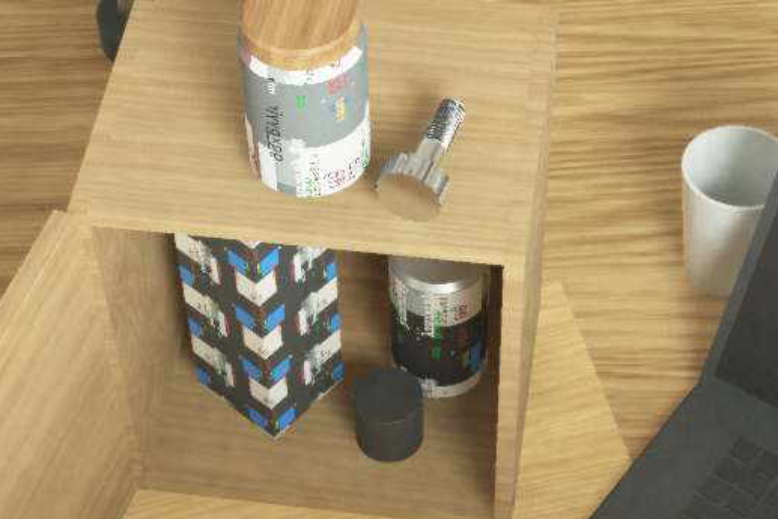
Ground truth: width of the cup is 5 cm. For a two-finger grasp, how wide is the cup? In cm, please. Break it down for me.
True span = 5.0 cm (as stated)
So the width is 5.0 cm.
